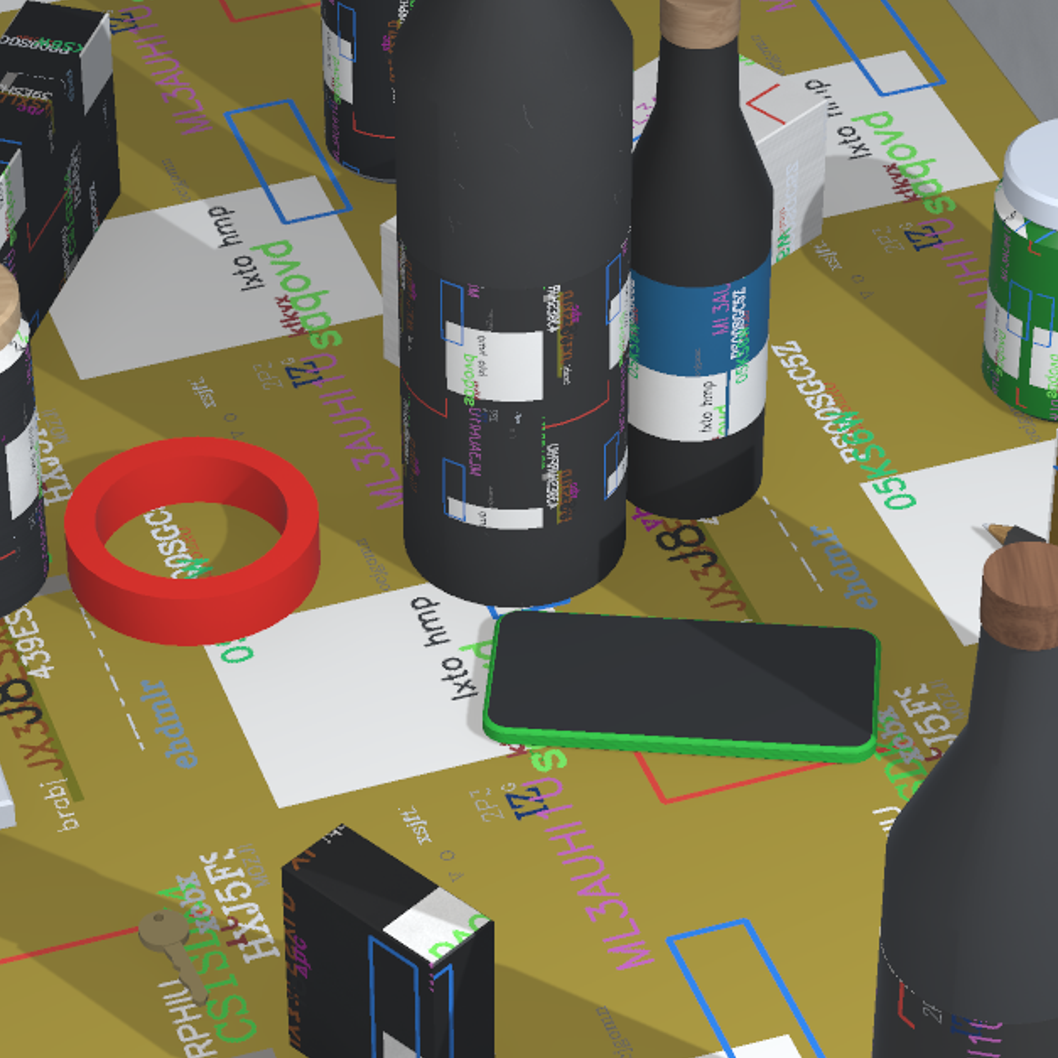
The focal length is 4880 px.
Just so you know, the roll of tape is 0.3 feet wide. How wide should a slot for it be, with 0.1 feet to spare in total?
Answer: 0.4 feet
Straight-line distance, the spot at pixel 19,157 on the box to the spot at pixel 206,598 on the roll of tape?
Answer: 0.7 feet
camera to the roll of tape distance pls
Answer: 5.7 feet
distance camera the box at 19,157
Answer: 6 feet
